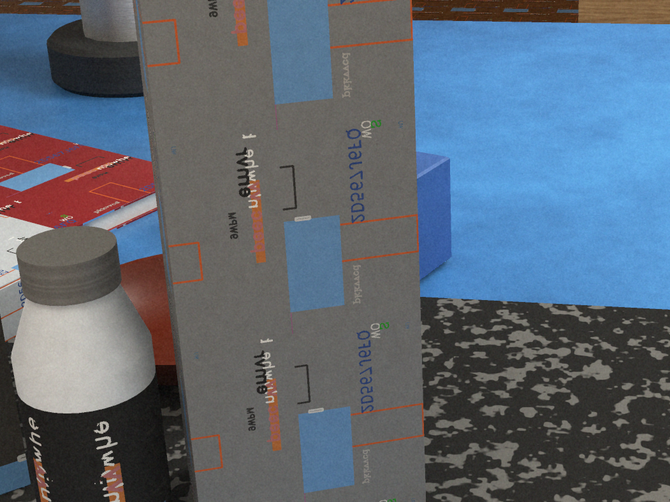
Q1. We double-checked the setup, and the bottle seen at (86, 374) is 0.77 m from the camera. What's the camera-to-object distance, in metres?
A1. That's 0.77 m.

